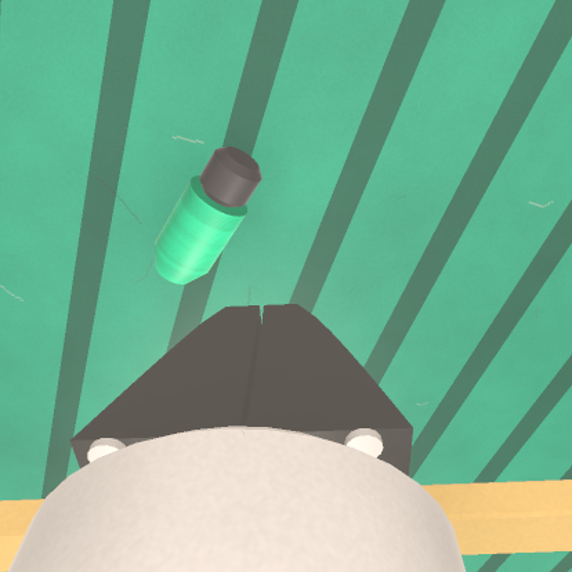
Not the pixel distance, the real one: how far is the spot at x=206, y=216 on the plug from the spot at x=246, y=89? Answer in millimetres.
Approximately 39 millimeters.

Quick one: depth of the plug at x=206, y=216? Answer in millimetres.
I'd estimate 150 millimeters.

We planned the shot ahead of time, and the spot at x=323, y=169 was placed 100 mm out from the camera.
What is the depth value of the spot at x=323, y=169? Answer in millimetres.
The stated value is 100 millimeters.

